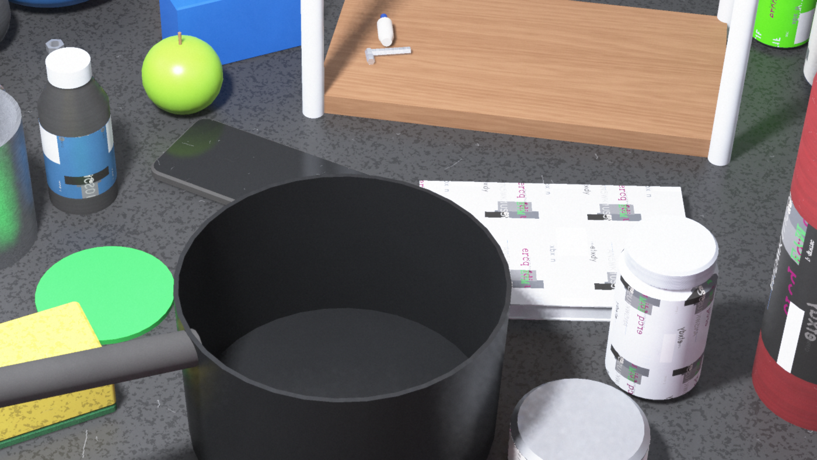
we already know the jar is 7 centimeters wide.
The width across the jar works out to 7 centimeters.
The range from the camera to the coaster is 141 centimeters.
